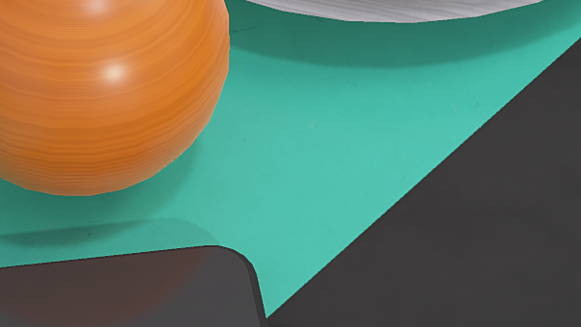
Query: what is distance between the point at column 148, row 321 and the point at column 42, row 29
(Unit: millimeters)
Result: about 66 mm
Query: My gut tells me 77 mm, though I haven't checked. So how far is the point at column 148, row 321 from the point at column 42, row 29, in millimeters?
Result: about 66 mm
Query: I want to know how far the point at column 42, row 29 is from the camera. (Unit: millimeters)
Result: about 843 mm
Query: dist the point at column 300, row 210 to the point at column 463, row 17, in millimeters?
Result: about 59 mm
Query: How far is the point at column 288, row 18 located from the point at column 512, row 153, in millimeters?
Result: about 64 mm
